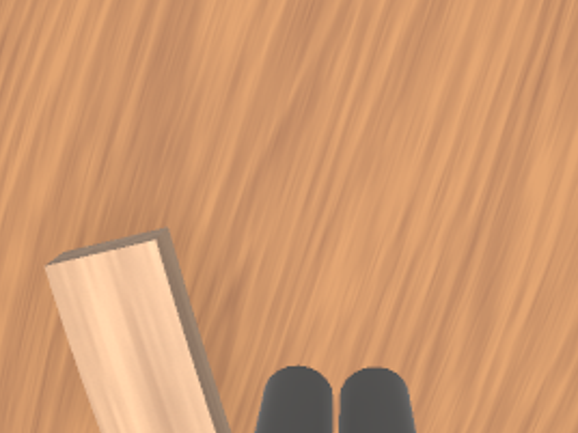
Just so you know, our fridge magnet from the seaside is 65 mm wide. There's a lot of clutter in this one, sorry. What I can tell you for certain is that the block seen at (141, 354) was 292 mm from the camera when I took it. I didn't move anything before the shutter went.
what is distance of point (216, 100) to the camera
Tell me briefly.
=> The distance from the camera to point (216, 100) is 295 mm.
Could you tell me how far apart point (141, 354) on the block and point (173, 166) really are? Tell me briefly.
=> Point (141, 354) on the block and point (173, 166) are 69 mm apart.
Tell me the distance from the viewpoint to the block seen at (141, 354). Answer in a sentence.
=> Relative to the camera, the block seen at (141, 354) sits at a depth of 292 mm.
